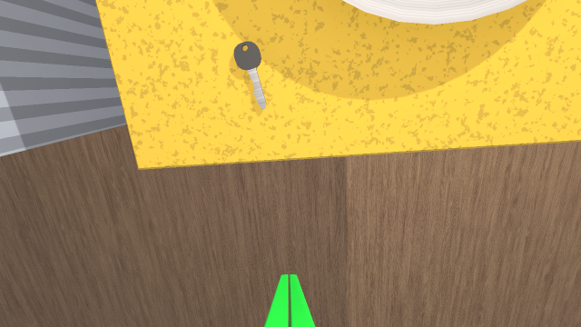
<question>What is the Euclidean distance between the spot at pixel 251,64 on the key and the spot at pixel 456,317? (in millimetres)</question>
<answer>About 1439 mm</answer>
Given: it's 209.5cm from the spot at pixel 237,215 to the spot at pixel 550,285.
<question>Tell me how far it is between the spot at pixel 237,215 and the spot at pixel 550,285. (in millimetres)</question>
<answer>2095 mm</answer>
